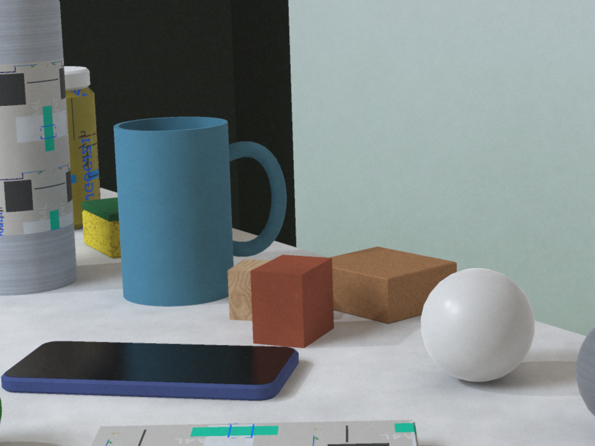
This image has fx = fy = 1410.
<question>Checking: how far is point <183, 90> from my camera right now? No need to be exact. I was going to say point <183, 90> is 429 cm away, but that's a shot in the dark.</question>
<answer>338 cm</answer>
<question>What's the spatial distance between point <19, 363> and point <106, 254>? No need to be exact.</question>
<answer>29 cm</answer>
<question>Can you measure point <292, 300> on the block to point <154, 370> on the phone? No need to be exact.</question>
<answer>10 cm</answer>
